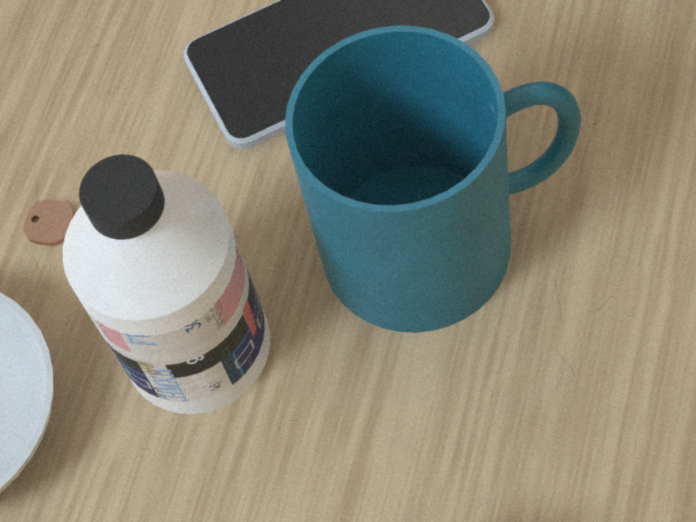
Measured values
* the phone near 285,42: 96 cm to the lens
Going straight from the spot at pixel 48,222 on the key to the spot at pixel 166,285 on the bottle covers 21 cm.
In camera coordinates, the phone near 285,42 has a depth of 96 cm.
